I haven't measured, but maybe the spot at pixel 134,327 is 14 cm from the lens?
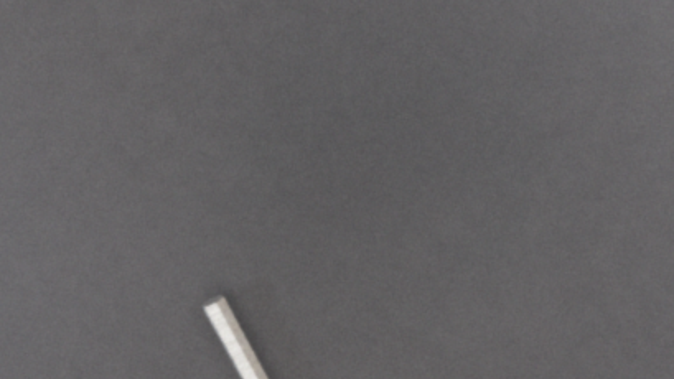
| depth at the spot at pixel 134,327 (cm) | 14.7 |
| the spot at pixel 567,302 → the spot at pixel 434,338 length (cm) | 2.3 |
